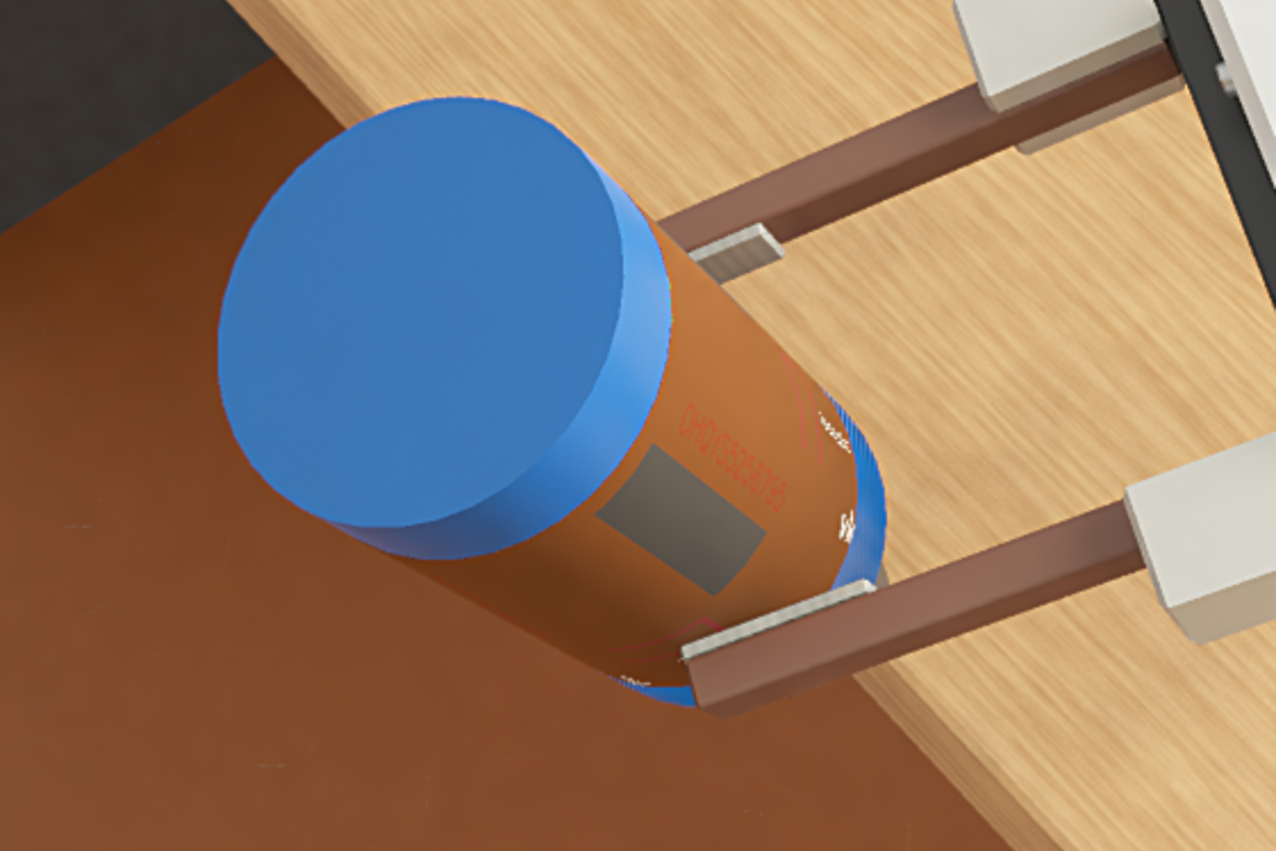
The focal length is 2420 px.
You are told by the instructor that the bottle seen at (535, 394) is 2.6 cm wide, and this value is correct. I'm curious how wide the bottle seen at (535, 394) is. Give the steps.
Actual span ~ 2.6 cm, as given
There's nothing to calculate: the width is 2.6 cm.
